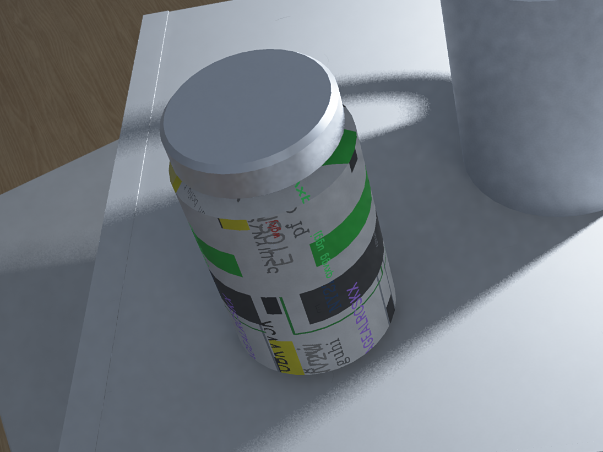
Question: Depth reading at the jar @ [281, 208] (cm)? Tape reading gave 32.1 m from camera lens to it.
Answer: About 32.1 cm, going by the photo. Is 32.1 m a typo?

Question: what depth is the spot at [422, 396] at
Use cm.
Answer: ~37.5 cm

